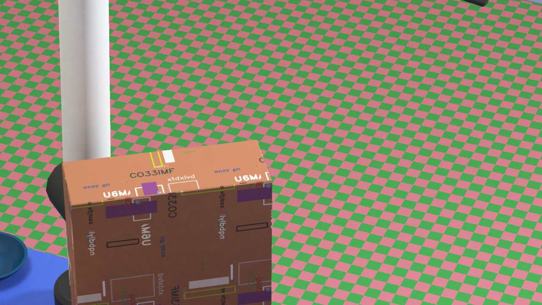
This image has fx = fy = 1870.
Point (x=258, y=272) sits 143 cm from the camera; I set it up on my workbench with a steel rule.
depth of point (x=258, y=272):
143 cm
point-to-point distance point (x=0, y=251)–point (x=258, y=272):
29 cm
